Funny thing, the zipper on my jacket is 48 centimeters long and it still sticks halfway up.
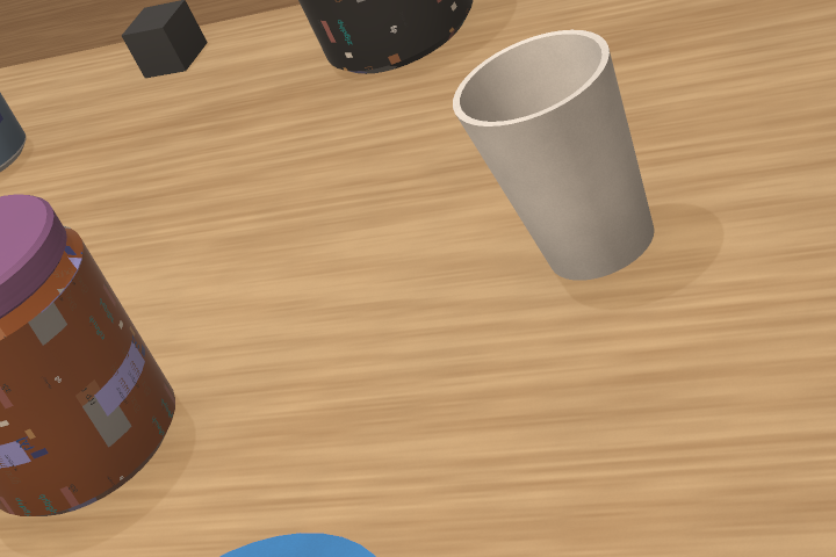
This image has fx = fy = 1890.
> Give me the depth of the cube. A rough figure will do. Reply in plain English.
The distance from the camera to the cube is 108 centimeters.
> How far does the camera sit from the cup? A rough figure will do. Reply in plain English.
The distance between the lens and the cup is 72 centimeters.
